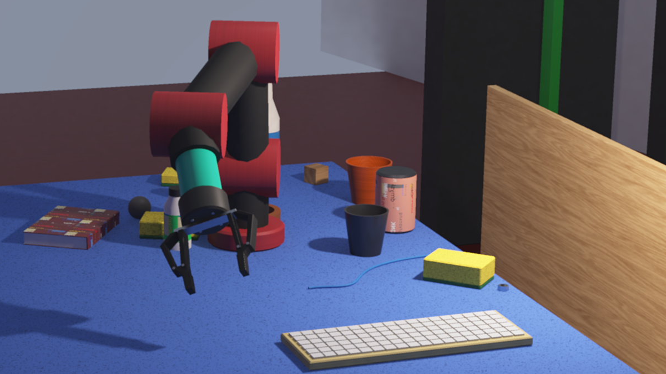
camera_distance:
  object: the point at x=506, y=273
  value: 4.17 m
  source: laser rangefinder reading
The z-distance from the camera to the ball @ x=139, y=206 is 3.6 m.
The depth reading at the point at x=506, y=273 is 4.17 m.
